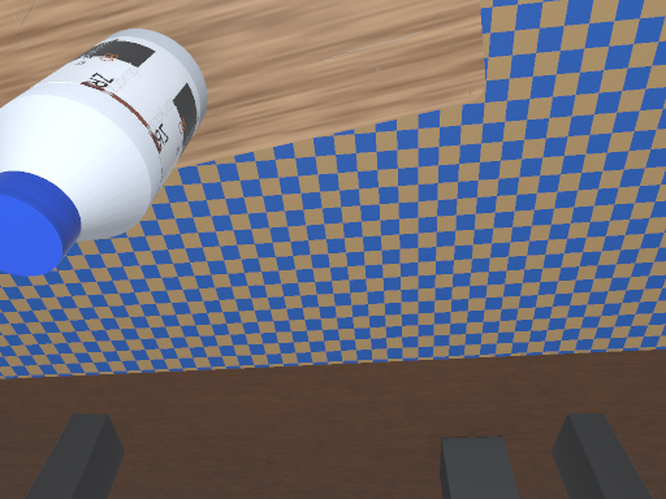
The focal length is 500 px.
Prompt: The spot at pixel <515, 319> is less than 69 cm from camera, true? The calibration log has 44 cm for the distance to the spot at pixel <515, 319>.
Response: yes

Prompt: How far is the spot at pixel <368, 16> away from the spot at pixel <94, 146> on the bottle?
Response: about 18 cm

